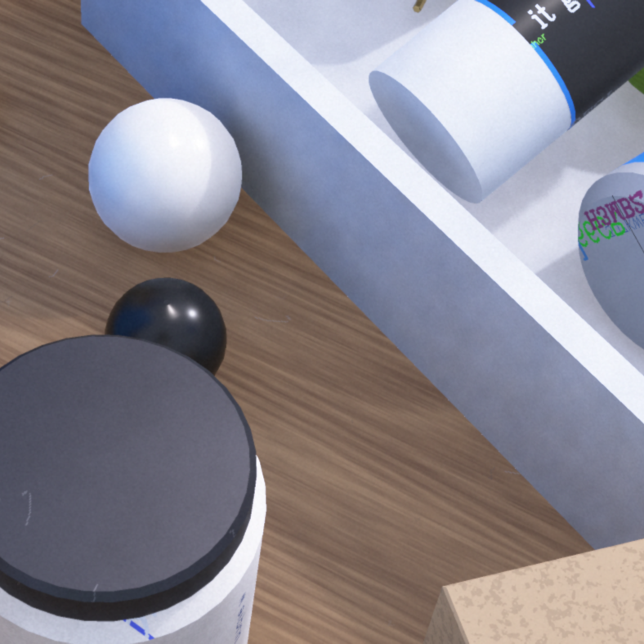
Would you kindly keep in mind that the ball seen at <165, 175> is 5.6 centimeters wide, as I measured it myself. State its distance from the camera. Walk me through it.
Real span = 5.6 cm (from the question)
Endpoints: (111, 121), (219, 229)
Span in the image = sqrt((219 - 111)**2 + (229 - 121)**2) = 153 px
Focal length ~ 1700 px
Depth = focal length * real span / span in the image = 1700 * 5.6 / 153 = 62.2 cm
